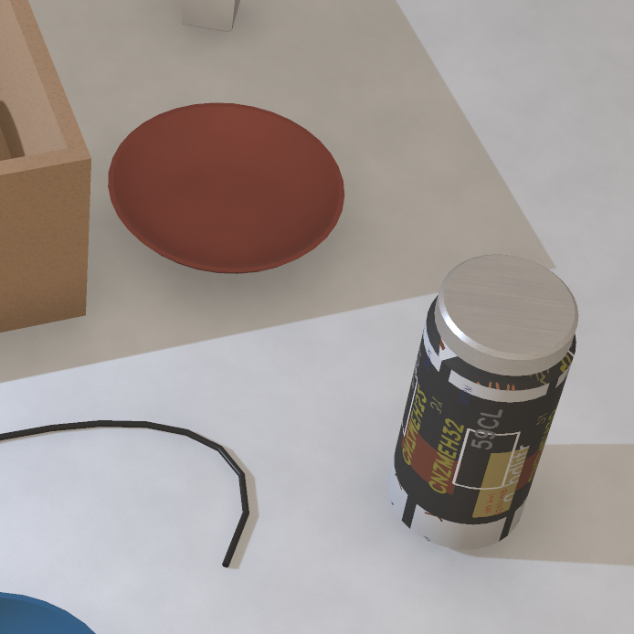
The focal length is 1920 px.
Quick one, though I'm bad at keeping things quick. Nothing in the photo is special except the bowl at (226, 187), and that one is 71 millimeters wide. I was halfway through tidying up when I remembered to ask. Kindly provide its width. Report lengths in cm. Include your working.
Real span ≈ 7.1 cm, as given
So the width is 7.1 cm.
